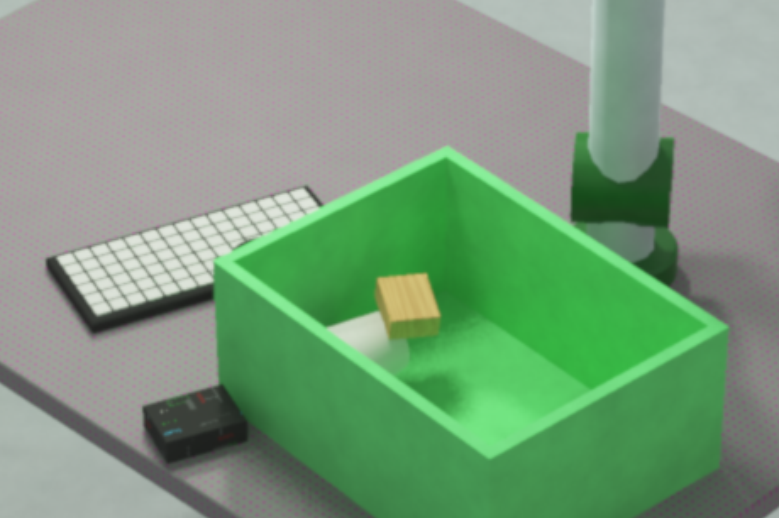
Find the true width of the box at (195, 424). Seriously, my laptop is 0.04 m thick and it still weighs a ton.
My estimate is 0.09 m.

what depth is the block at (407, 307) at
It's roughly 3.44 m from the lens.

